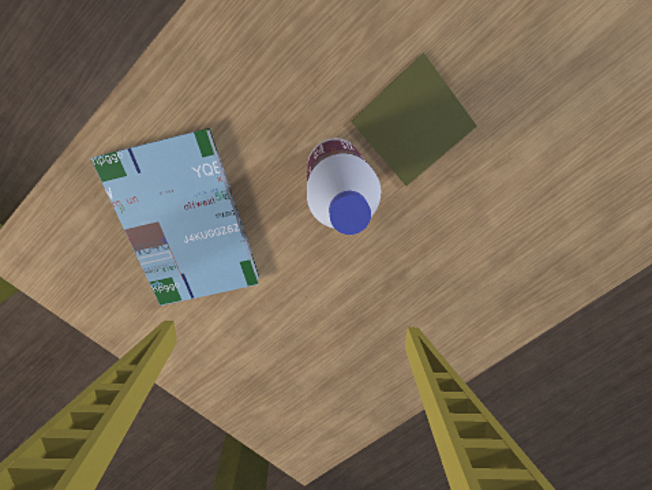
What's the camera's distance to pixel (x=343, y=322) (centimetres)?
51.7 centimeters from the camera.
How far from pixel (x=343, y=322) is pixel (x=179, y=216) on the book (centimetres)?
I'd say 26.2 centimeters.
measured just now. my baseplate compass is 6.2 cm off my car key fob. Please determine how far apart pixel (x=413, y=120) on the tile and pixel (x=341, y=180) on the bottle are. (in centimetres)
It comes to 17.7 centimeters.
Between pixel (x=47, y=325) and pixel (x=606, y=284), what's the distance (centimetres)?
Roughly 198 centimeters in a straight line.
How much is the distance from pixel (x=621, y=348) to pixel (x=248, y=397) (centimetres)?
It comes to 196.3 centimeters.
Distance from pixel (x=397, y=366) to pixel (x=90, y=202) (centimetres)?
47.3 centimeters or so.
